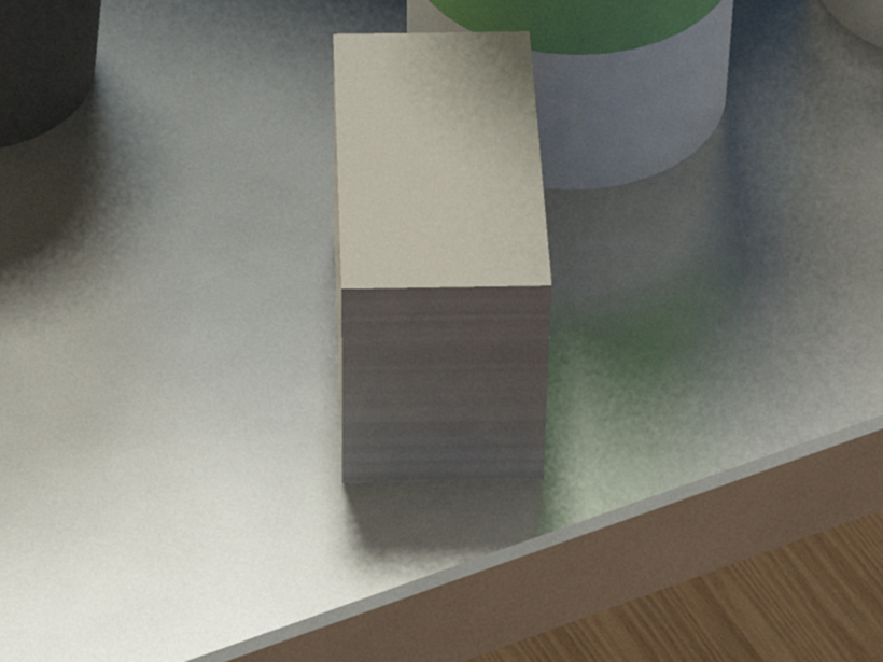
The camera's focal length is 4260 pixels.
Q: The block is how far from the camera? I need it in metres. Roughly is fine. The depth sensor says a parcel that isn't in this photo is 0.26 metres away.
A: 0.88
